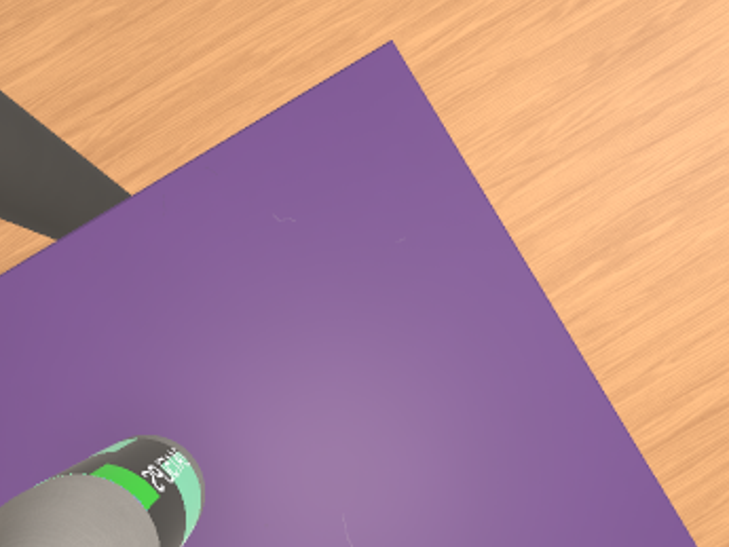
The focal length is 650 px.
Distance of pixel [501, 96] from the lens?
Roughly 1.043 meters
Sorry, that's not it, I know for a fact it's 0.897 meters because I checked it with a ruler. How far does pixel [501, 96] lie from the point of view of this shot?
0.897 meters
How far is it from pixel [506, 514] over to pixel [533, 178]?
Roughly 0.633 meters
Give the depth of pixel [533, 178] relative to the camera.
Roughly 0.889 meters
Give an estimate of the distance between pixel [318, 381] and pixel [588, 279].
Roughly 0.642 meters
